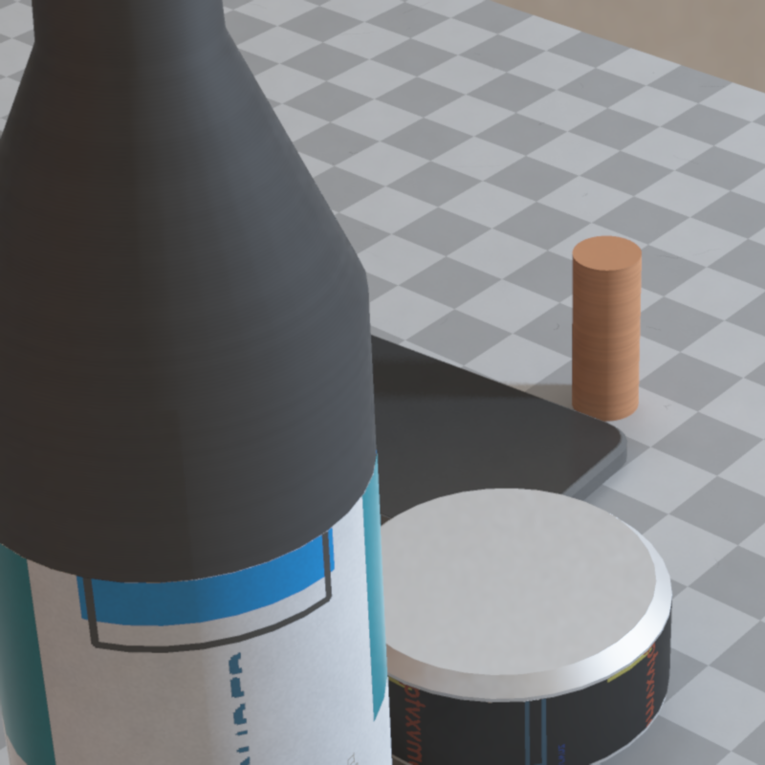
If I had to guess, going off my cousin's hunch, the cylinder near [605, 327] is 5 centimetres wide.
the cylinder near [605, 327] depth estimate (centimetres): 74
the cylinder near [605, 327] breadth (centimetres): 2
